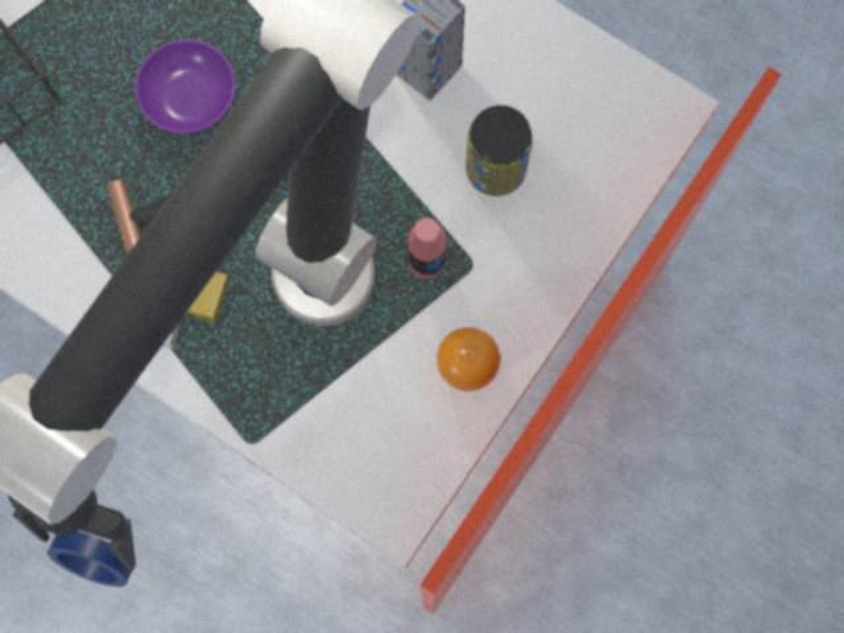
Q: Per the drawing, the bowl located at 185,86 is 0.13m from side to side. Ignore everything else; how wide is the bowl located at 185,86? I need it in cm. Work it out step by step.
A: Real size = 13.0 cm (given)
Answer: 13.0 cm
